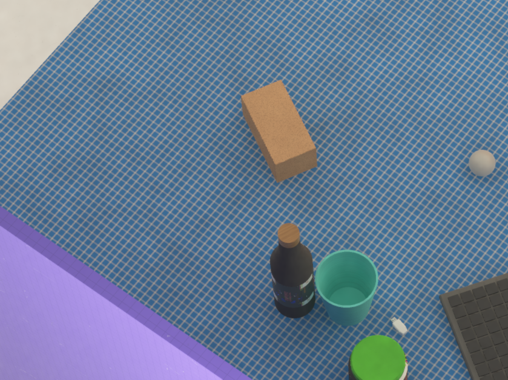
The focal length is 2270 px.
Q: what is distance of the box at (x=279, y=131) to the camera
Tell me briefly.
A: The depth of the box at (x=279, y=131) is 336 centimetres.
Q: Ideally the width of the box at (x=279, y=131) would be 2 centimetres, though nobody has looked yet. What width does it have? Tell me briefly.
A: Width-wise, the box at (x=279, y=131) comes in at 7 centimetres.
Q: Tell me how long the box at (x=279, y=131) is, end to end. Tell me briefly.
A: The longest visible dimension of the box at (x=279, y=131) is 14 centimetres.
